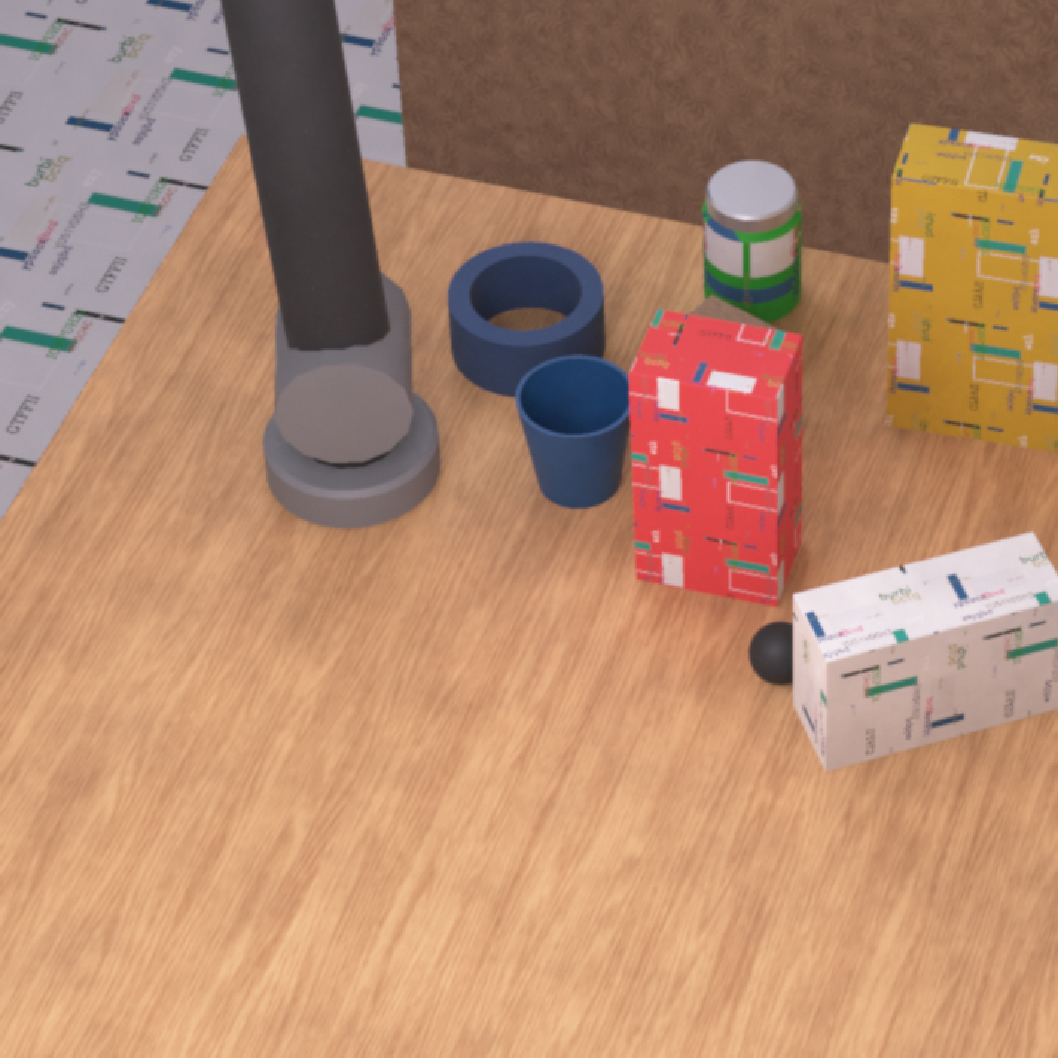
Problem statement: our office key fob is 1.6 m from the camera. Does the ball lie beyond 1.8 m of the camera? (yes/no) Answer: yes
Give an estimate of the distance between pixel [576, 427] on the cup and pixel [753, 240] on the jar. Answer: approximately 0.18 m
